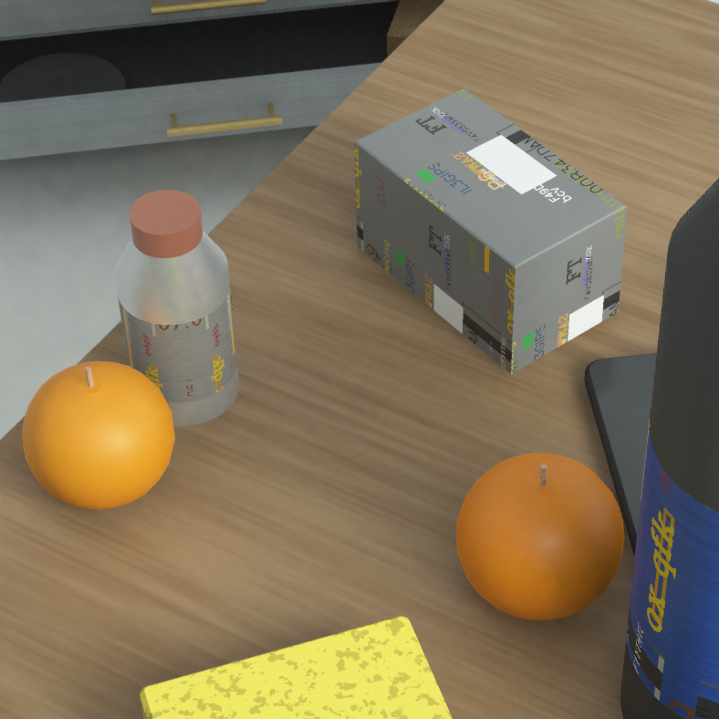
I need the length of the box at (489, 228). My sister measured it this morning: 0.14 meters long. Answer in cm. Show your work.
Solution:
Actual size: about 14.0 cm (from the question)
So the length is 14.0 cm.
